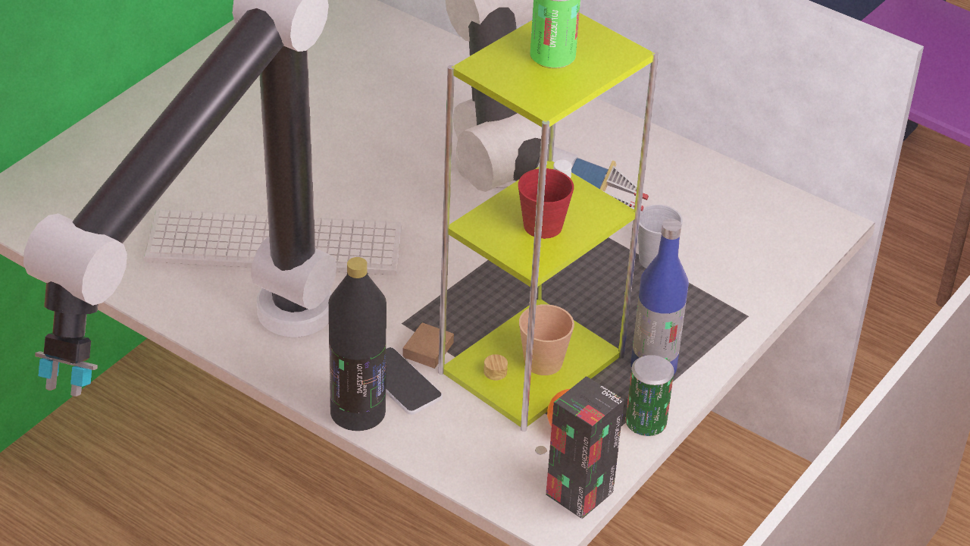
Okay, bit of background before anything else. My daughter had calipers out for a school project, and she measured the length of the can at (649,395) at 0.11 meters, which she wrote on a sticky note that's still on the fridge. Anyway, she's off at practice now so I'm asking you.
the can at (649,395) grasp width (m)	0.05
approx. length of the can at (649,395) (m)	0.11
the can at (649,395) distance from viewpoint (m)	2.59
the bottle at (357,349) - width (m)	0.07
